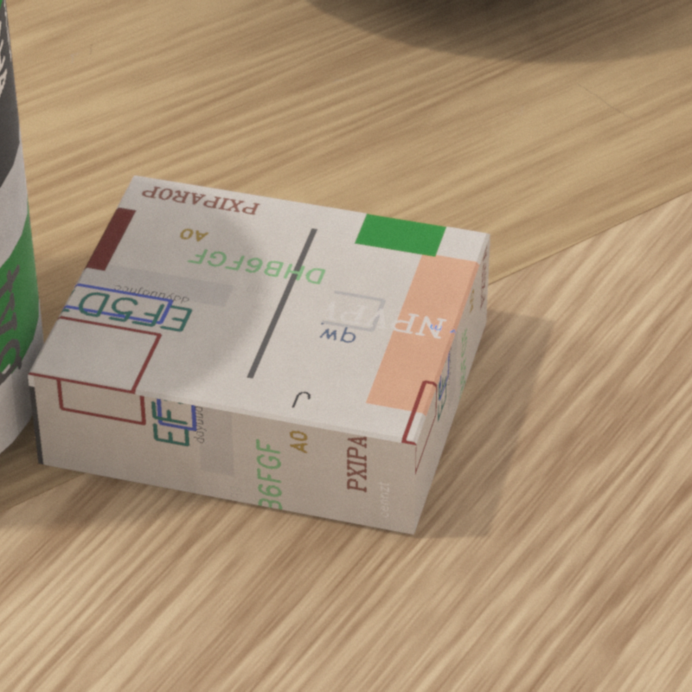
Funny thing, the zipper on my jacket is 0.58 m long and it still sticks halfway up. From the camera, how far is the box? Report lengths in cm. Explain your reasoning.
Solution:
True size ≈ 9.4 cm
Edge pixels: (63, 310), (464, 386)
Size in pixels = √((464 − 63)² + (386 − 310)²) = 408 px
Focal length ≈ 2530 px
Depth = focal length × true size / size in pixels = 2530 × 9.4 / 408 = 58.3 cm
